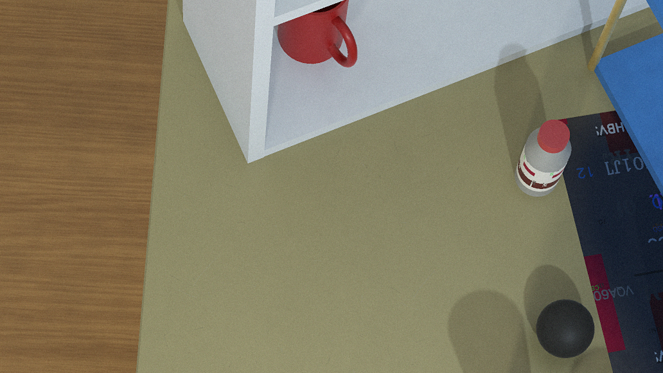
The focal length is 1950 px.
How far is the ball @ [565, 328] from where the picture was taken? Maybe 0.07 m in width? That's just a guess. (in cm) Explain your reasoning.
True size ≈ 5.5 cm
Opposite edges: (537, 334), (593, 322)
Size in the image = sqrt((593 - 537)^2 + (334 - 322)^2) = 57 px
Depth = focal length * true size / size in the image = 1950 * 5.5 / 57 = 188.2 cm
